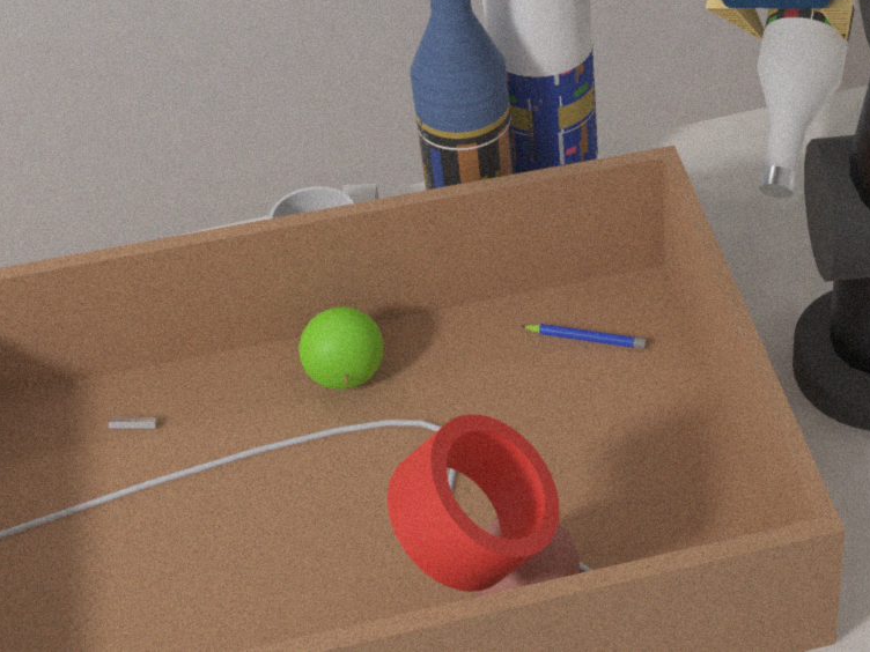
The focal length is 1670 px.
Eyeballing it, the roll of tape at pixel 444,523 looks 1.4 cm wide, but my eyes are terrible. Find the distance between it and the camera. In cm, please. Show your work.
Physical size ≈ 10.6 cm
Edges: (408, 554), (536, 452)
Size in the image = √((536 − 408)² + (554 − 452)²) = 164 px
Distance = focal length × physical size / size in the image = 1670 × 10.6 / 164 = 107.9 cm
